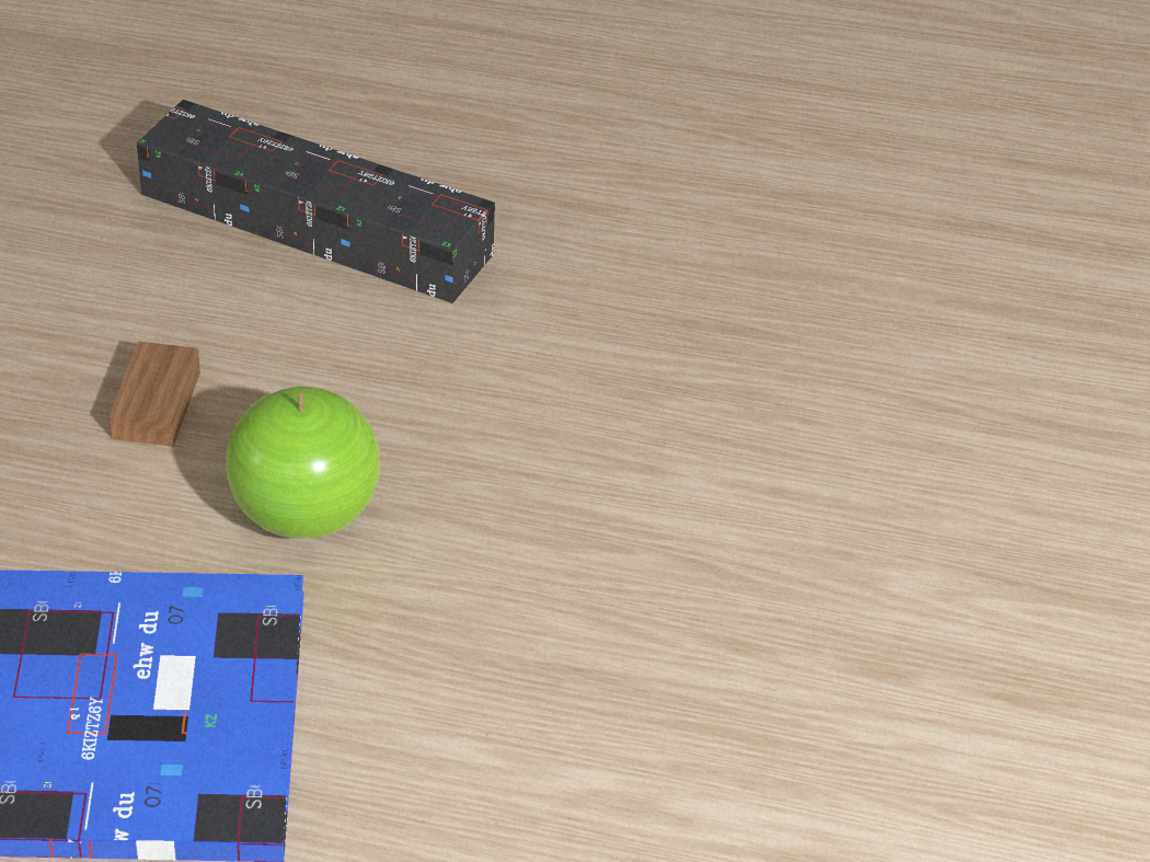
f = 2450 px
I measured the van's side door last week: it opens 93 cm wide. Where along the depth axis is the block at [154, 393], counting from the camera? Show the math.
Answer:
True size ~ 3.6 cm
Opposite edges: (123, 382), (187, 405)
Apparent size = sqrt((187 - 123)**2 + (405 - 382)**2) = 68 px
Distance from the camera = focal length * true size / apparent size = 2450 * 3.6 / 68 = 129.7 cm
